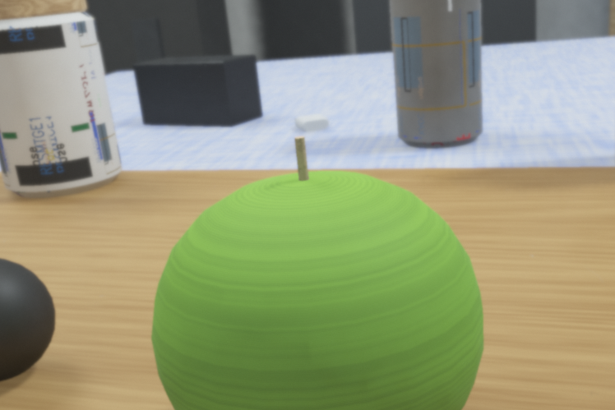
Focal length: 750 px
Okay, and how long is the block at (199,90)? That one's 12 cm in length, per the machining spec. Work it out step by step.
Physical span = 12.0 cm (as stated)
There's nothing to calculate: the length is 12.0 cm.
